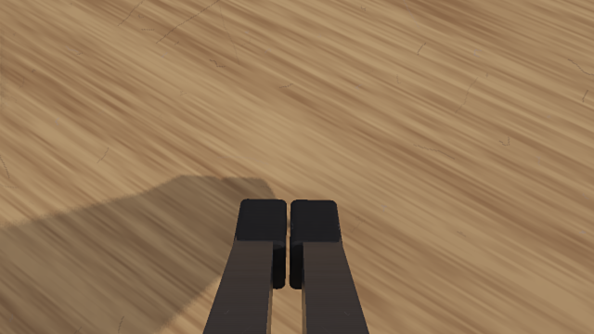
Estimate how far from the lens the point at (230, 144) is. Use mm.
127 millimeters
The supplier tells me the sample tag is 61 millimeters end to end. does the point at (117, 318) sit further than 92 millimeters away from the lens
Yes
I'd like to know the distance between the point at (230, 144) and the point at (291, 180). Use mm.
18 millimeters
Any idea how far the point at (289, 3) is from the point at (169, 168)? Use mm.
56 millimeters
